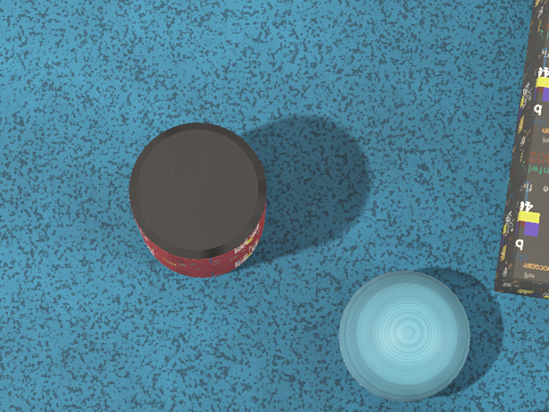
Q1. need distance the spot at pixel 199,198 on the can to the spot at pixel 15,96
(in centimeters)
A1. Around 17.2 cm

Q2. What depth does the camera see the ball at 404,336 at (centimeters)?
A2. Around 121.1 cm

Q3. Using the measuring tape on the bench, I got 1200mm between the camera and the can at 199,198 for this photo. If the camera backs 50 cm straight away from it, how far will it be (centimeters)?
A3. 170 cm

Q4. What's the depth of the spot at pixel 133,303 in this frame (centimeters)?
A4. Around 132 cm

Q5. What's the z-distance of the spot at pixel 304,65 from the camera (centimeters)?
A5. Around 133.5 cm

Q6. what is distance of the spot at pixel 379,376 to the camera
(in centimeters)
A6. Around 126.1 cm

